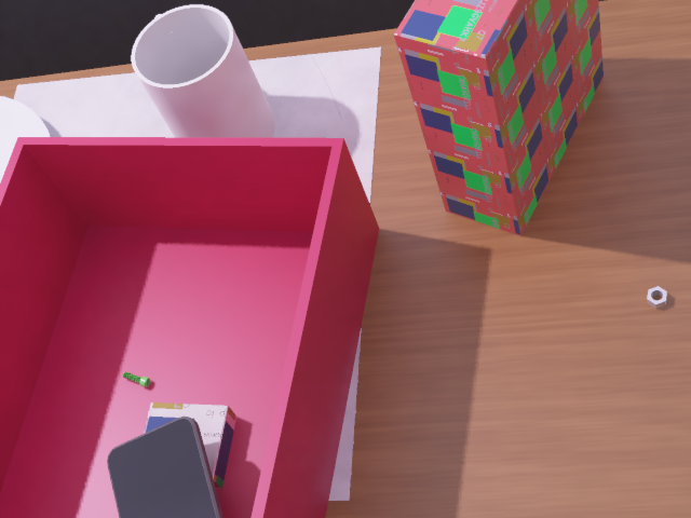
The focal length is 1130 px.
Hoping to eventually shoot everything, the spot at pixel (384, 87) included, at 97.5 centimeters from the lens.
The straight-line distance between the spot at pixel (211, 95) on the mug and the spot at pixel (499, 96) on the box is 25.4 centimeters.
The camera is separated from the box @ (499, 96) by 72.2 centimeters.
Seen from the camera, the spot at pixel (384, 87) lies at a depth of 96 centimeters.
